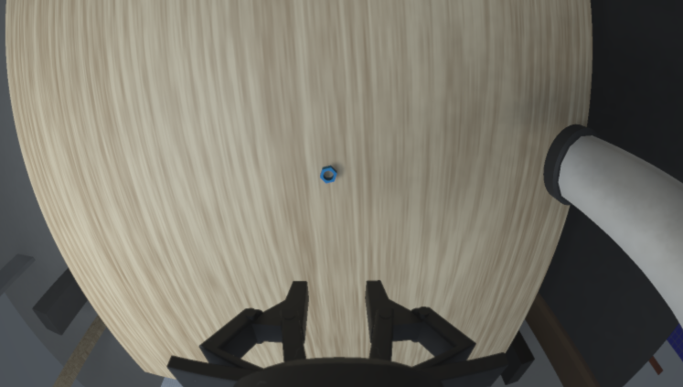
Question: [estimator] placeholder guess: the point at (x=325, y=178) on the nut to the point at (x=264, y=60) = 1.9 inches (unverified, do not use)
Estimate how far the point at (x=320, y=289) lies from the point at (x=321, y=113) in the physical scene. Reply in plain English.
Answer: Estimated: 7.4 inches.

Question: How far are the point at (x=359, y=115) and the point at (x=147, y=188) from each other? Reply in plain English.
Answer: approx 8.7 inches

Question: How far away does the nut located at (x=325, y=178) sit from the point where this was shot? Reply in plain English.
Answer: Somewhere near 9.4 inches.

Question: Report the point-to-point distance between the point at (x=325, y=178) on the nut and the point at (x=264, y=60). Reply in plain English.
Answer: 4.4 inches or so.

